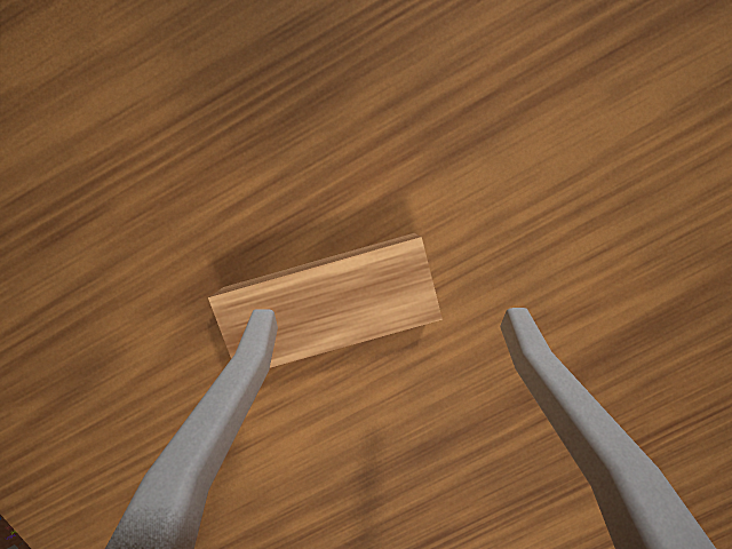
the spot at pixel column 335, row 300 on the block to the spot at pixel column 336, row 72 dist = 12.1 cm
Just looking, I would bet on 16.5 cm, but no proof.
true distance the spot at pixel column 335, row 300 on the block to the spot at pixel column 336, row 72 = 12.1 cm
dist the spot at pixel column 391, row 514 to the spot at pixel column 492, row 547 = 7.7 cm
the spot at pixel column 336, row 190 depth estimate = 21.3 cm
